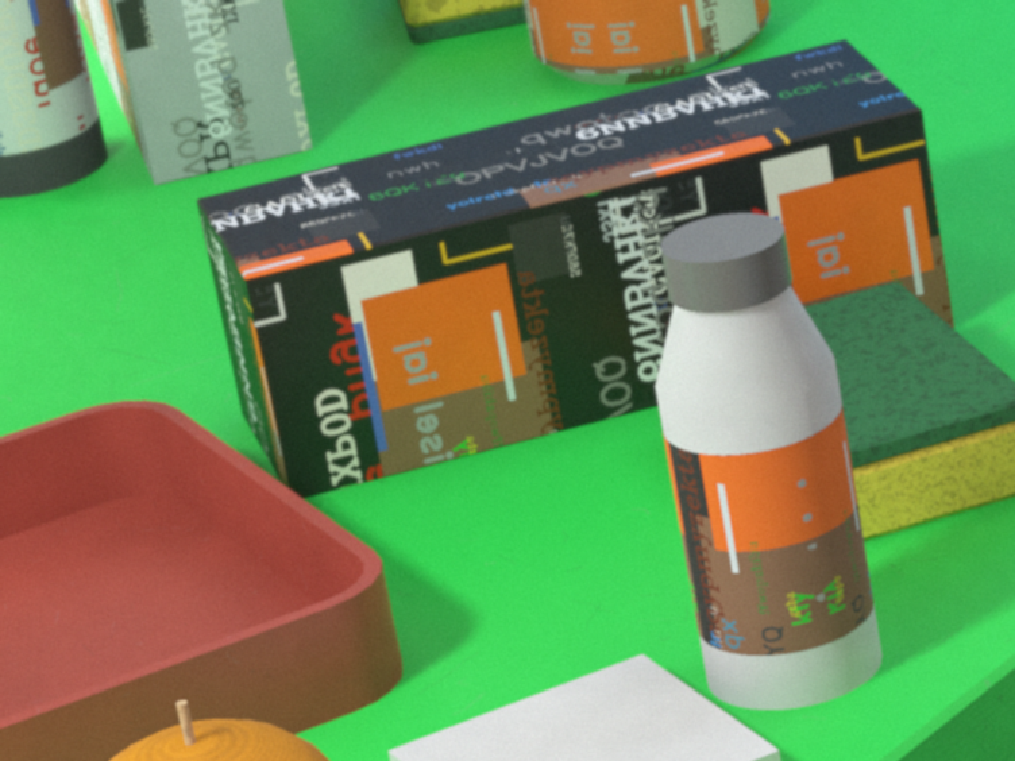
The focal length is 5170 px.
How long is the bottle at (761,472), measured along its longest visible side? Around 12 cm long.
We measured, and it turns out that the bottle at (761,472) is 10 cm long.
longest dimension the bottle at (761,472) 10 cm, as you mentioned.
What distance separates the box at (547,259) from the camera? Depth: 116 cm.
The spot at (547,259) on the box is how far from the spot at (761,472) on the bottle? I get 16 cm.
